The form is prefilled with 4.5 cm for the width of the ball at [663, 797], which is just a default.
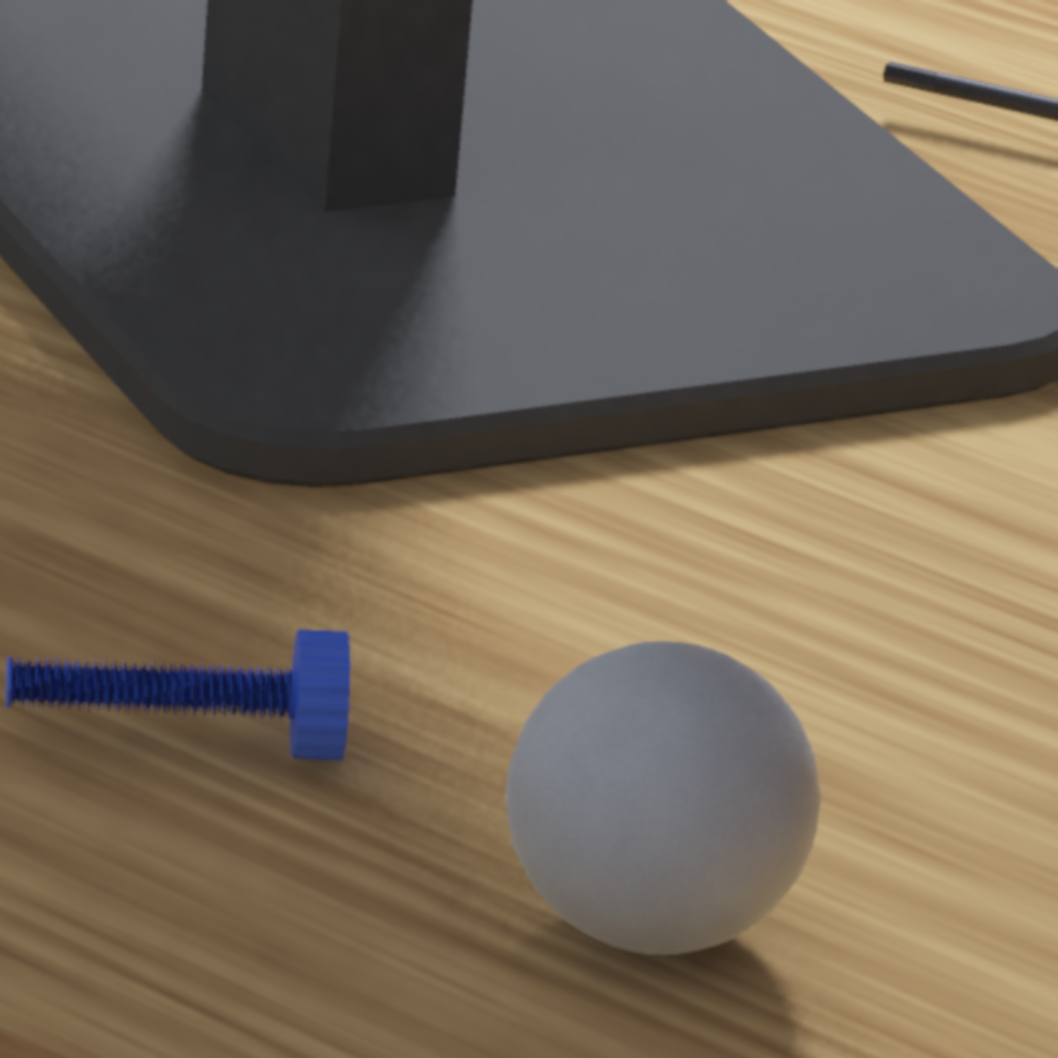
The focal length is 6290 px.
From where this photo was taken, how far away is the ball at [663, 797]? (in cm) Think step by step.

Physical span: about 4.3 cm
Endpoints: (509, 823), (816, 772)
Apparent span = sqrt((816 - 509)^2 + (823 - 772)^2) = 311 px
Distance from the camera = focal length * physical span / apparent span = 6290 * 4.3 / 311 = 87.0 cm
